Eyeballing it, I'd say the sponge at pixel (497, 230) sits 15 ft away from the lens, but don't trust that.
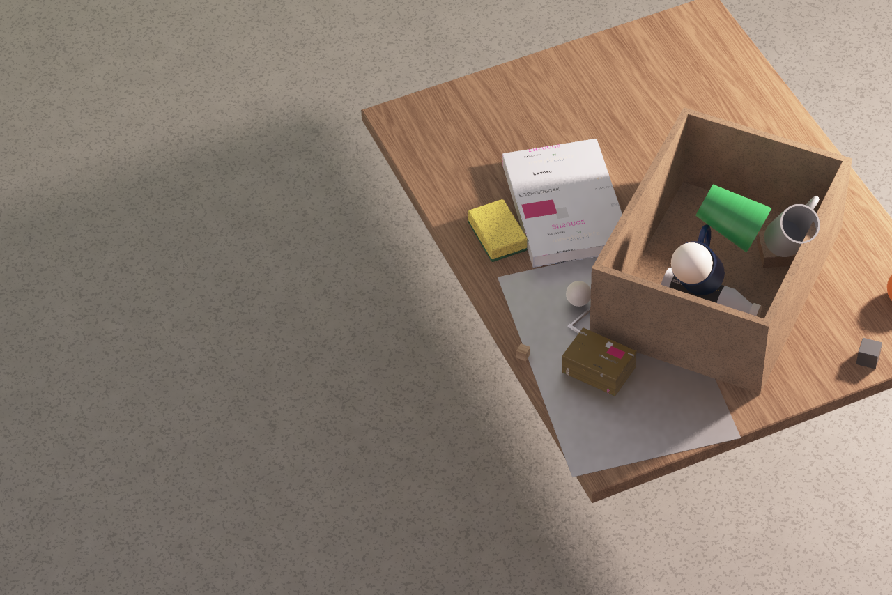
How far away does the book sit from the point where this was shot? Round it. 13 ft
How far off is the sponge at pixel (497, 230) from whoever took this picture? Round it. 13 ft
